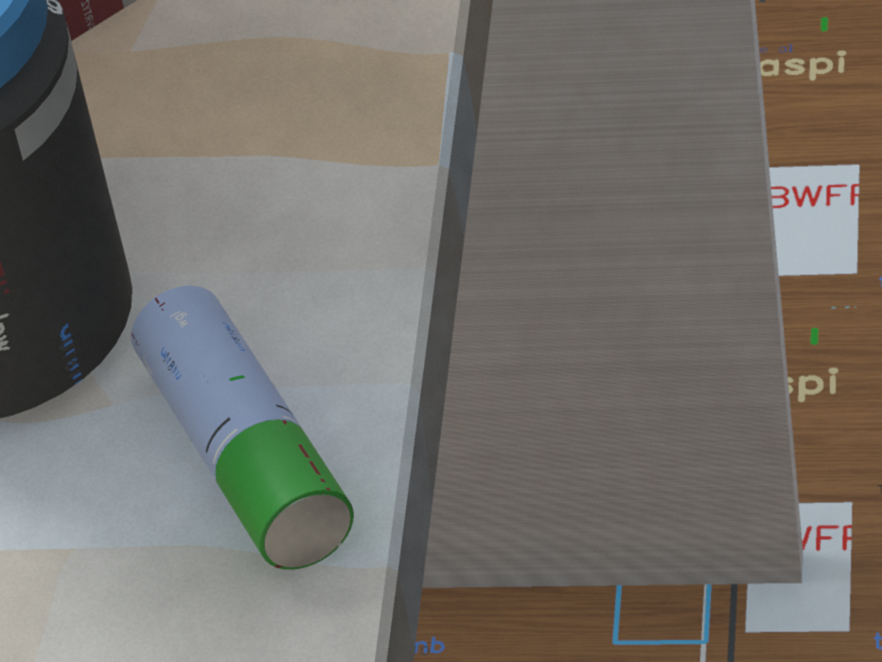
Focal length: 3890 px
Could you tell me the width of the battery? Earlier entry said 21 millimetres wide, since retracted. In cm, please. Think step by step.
Distance ≈ 80.2 cm
Endpoints: (199, 453), (283, 400)
Span in pixels = √((283 - 199)² + (453 - 400)²) = 99 px
Actual span = distance · span in pixels / focal length = 80.2 · 99 / 3890 = 2.0 cm
